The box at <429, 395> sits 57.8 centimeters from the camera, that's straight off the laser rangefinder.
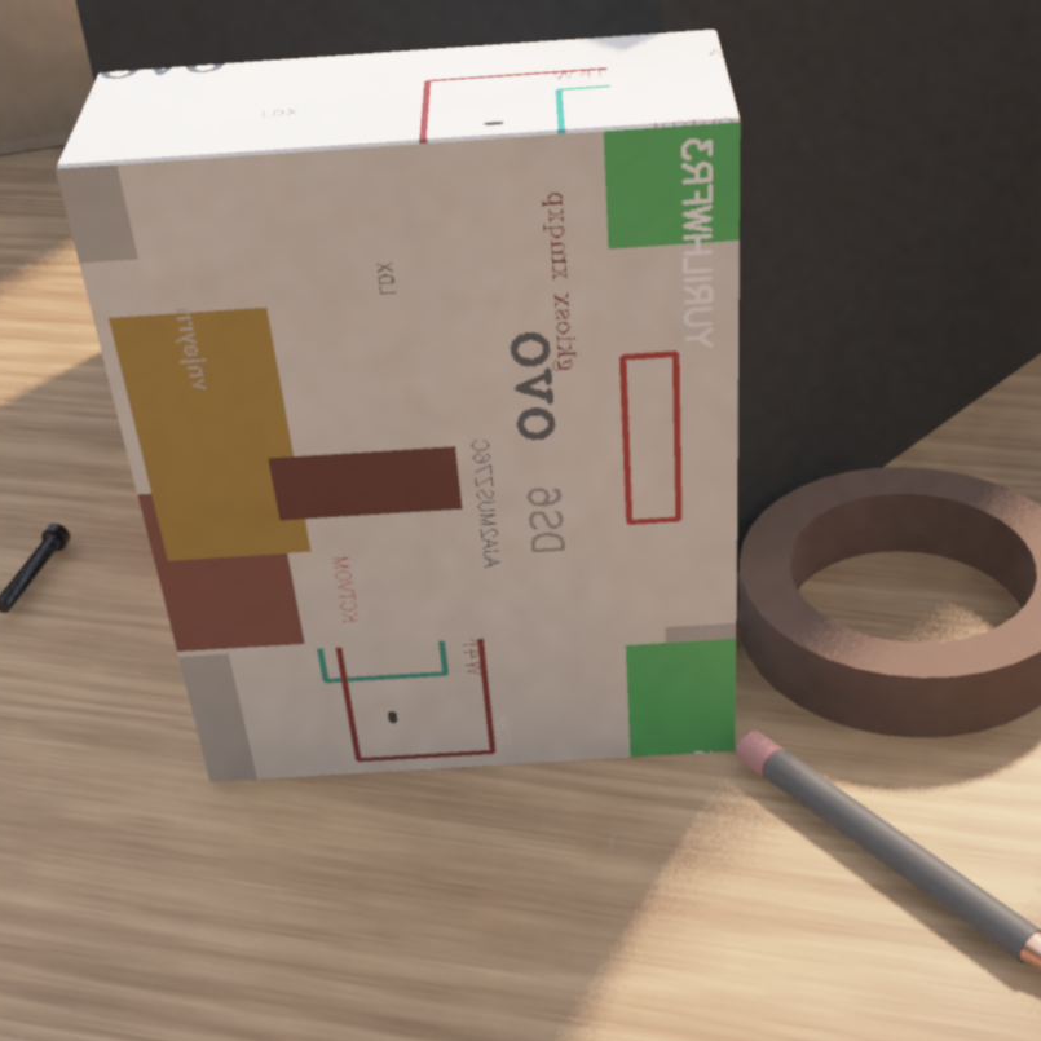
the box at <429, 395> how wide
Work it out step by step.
Distance from the camera = 57.8 cm (from the question)
Edges: (122, 432), (737, 389)
Size in the image = sqrt((737 - 122)^2 + (432 - 389)^2) = 617 px
Focal length: about 1740 px
True size = distance from the camera * size in the image / focal length = 57.8 * 617 / 1740 = 20.5 cm
